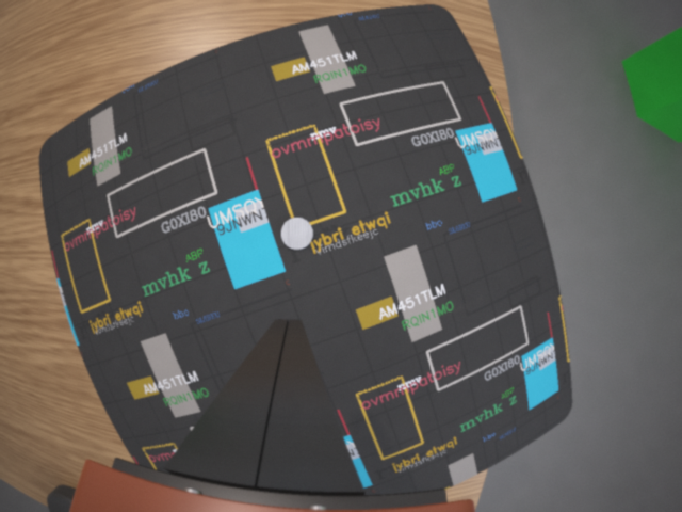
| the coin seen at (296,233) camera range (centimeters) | 20.2 |
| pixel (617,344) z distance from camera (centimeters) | 92.5 |
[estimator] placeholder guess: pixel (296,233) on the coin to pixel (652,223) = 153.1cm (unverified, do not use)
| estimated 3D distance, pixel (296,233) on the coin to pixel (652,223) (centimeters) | 164 |
